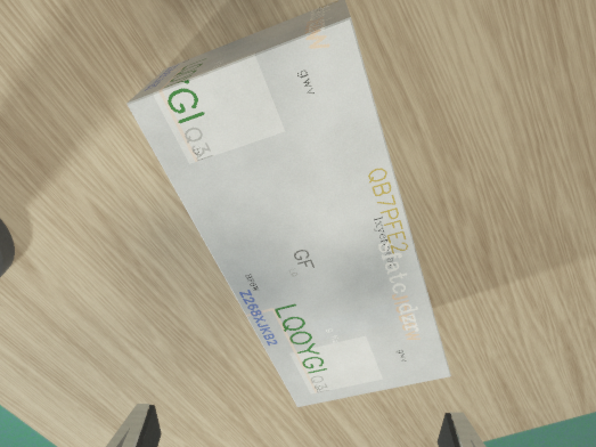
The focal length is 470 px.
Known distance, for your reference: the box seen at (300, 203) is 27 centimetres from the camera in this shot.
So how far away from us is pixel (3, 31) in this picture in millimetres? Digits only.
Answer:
299
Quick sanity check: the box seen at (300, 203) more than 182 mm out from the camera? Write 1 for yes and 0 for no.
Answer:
1
